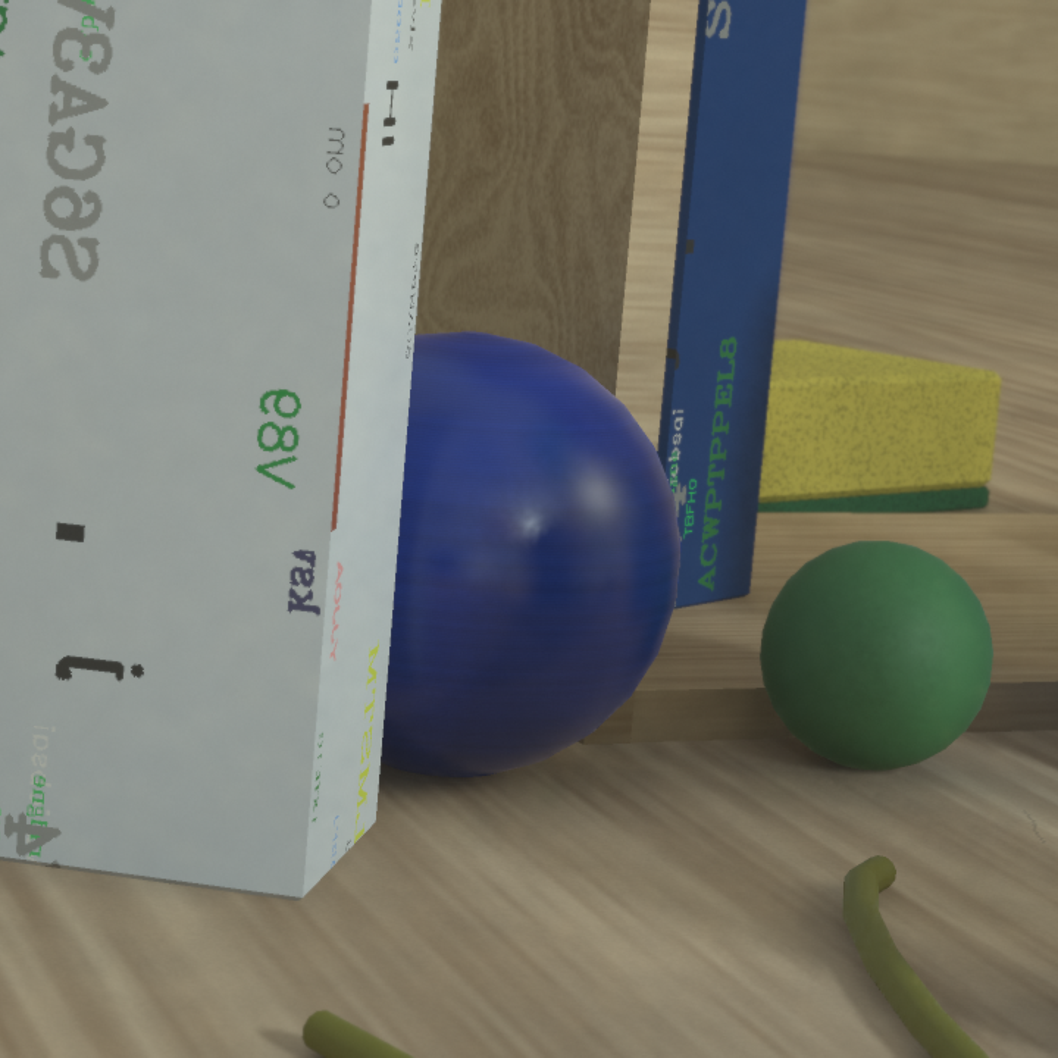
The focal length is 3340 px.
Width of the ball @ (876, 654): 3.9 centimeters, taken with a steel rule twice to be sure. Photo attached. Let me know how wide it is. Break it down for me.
Real span = 3.9 cm (as stated)
Answer: 3.9 cm
